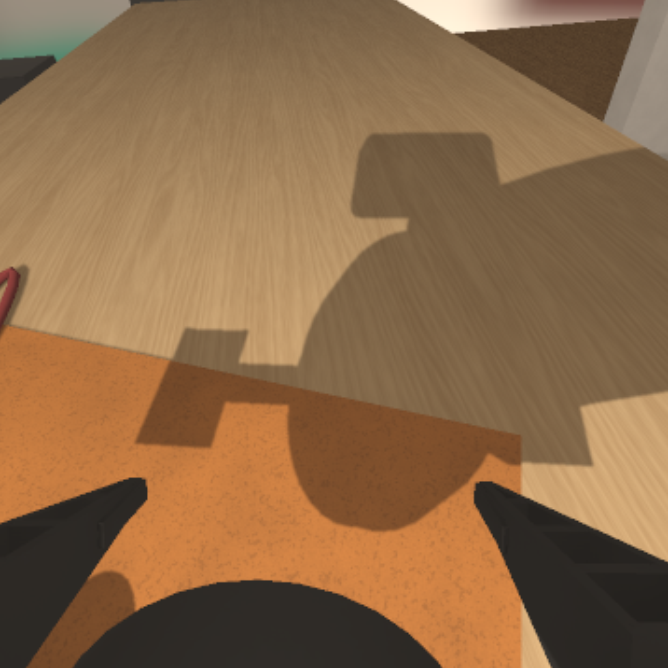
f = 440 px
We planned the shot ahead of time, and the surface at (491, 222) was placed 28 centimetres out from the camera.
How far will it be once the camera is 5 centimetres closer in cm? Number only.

23

